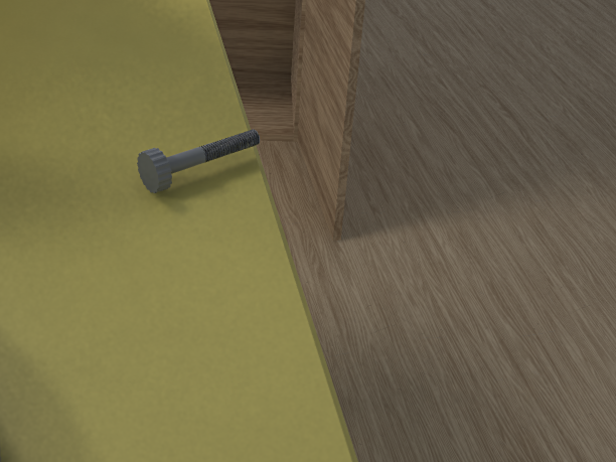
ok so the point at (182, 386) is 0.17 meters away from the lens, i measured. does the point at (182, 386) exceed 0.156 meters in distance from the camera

Yes

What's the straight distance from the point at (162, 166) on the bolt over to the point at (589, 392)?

It comes to 0.835 meters.

